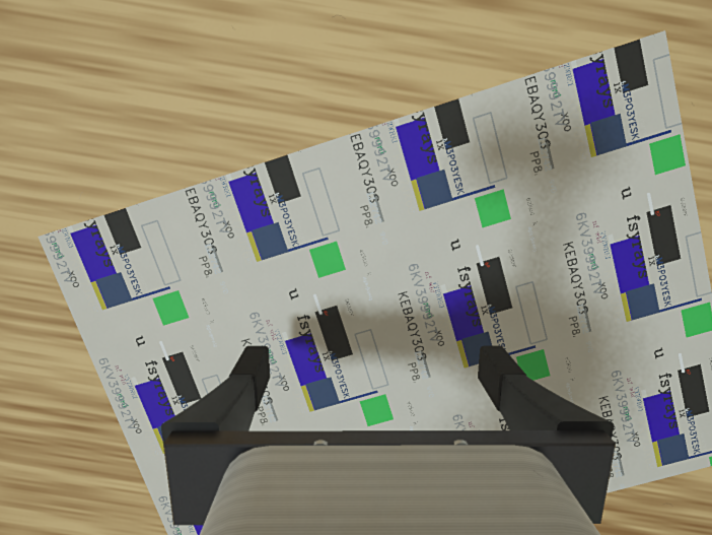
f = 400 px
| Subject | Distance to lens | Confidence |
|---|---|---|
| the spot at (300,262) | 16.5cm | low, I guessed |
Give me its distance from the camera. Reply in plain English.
The z-distance from the camera to the spot at (300,262) is 19.2cm.
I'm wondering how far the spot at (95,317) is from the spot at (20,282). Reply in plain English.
Going straight from the spot at (20,282) to the spot at (95,317) covers 3.9cm.
